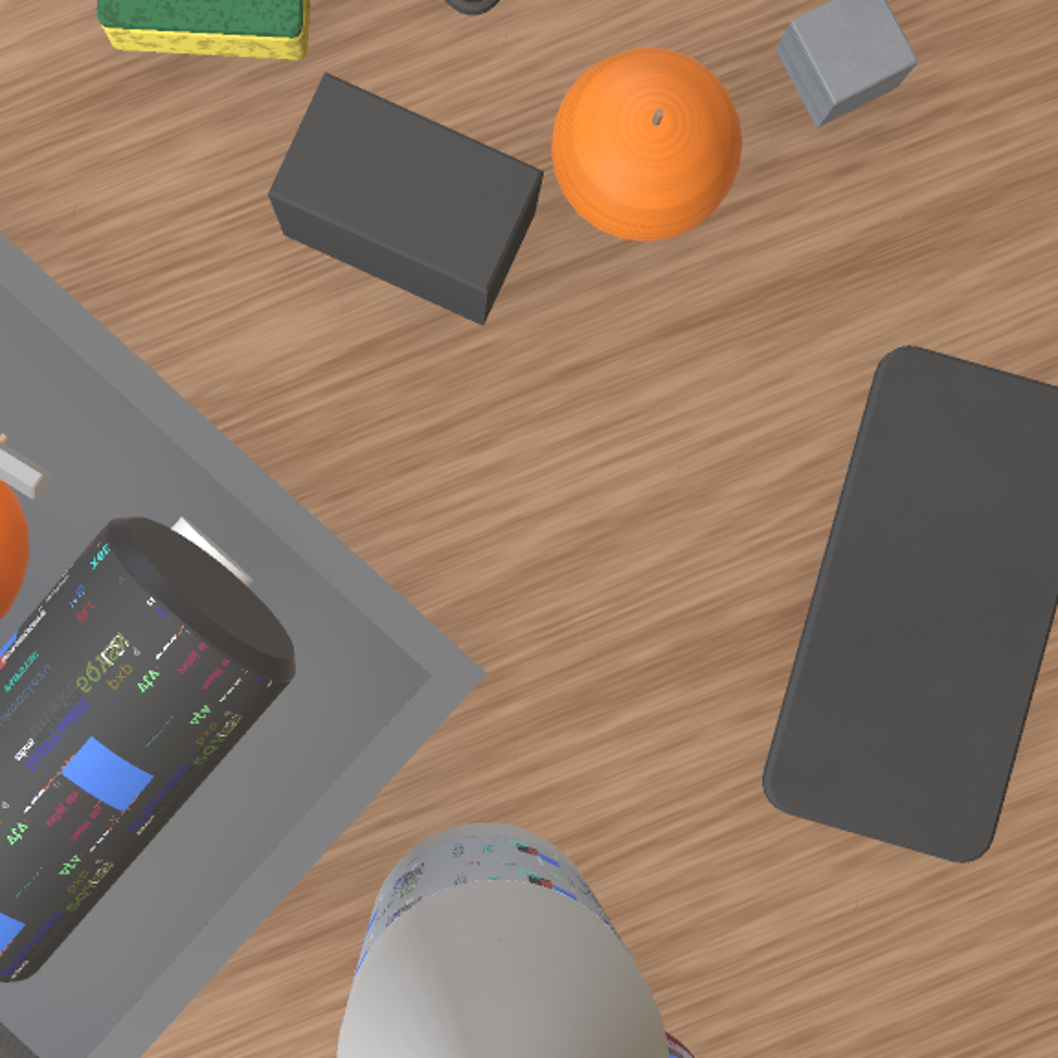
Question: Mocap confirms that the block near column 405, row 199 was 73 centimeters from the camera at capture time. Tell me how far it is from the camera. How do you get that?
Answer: Depth ≈ 73.0 cm, as given
So the depth is 73.0 cm.
